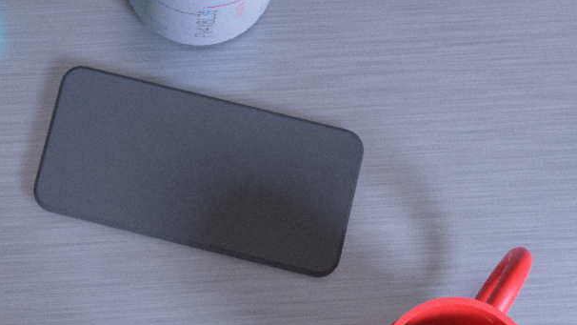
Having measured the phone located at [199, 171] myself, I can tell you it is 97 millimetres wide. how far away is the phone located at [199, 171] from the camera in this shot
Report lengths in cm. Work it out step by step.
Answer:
Actual span ≈ 9.7 cm (your figure)
Opposite edges: (181, 244), (217, 98)
Apparent span = sqrt((217 - 181)^2 + (244 - 98)^2) = 150 px
Focal length ≈ 2080 px
Depth = focal length * actual span / apparent span = 2080 * 9.7 / 150 = 134.5 cm
